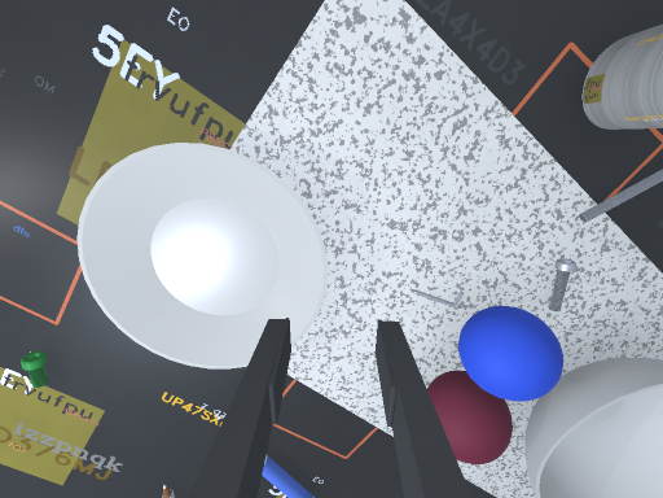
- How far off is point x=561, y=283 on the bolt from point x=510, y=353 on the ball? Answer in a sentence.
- The vector from point x=510, y=353 on the ball to point x=561, y=283 on the bolt has a length of 83 mm.
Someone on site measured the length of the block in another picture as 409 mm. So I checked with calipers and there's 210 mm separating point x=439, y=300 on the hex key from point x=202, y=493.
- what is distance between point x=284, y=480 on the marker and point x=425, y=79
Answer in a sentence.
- Going straight from point x=284, y=480 on the marker to point x=425, y=79 covers 375 mm.
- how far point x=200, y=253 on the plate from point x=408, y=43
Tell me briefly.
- Straight-line distance, point x=200, y=253 on the plate to point x=408, y=43: 197 mm.
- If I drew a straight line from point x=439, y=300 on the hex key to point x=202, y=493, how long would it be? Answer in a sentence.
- Taking depth into account, point x=439, y=300 on the hex key and point x=202, y=493 are 210 mm apart.
